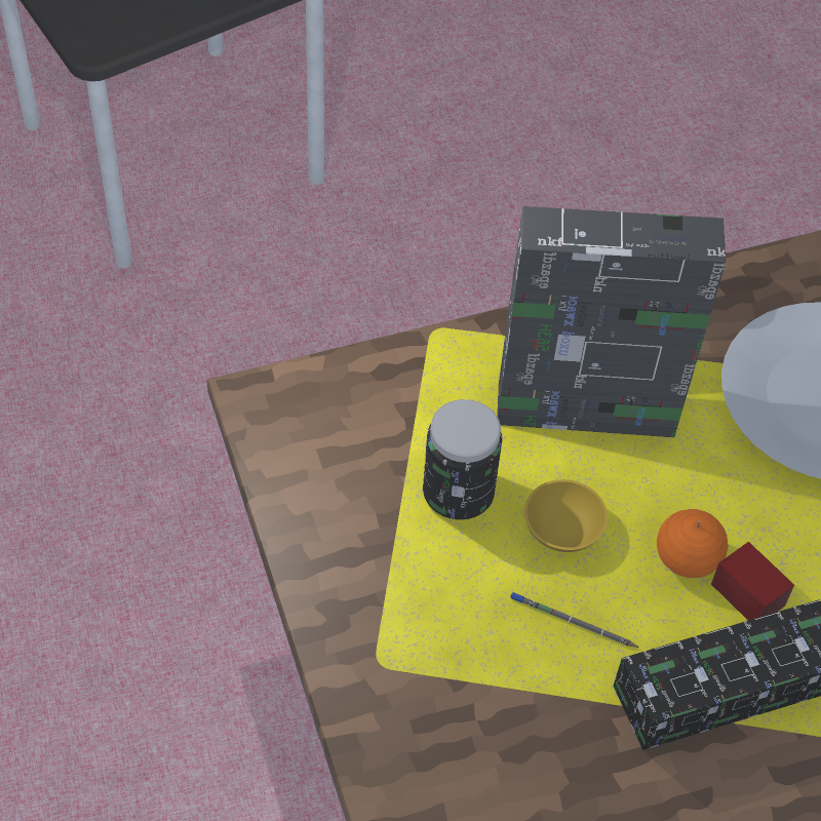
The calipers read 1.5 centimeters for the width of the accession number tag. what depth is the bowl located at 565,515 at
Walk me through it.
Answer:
Actual size ≈ 8.5 cm
Edges: (524, 515), (607, 515)
Apparent size = 607 - 524 = 83 px
Focal length ≈ 1680 px
Distance from the camera = focal length * actual size / apparent size = 1680 * 8.5 / 83 = 172.0 cm
